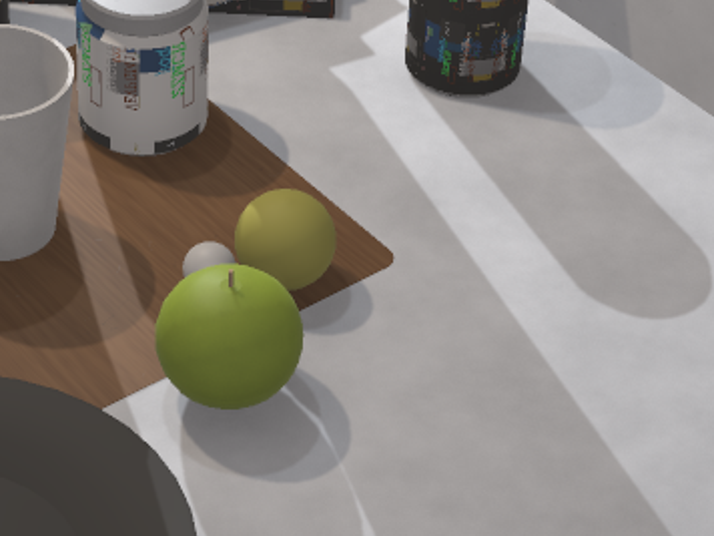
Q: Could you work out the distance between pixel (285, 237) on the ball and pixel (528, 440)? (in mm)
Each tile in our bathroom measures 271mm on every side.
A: approximately 173mm
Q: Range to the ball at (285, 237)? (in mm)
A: approximately 1276mm
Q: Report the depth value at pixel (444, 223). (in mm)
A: approximately 1368mm
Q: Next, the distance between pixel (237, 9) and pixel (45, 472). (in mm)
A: approximately 431mm
